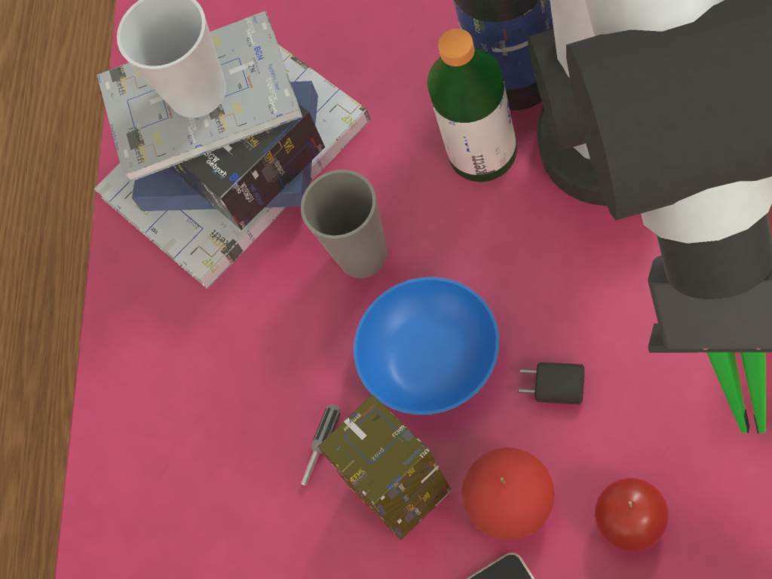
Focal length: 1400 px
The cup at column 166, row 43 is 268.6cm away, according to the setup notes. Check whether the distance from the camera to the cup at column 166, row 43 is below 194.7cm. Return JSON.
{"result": false}
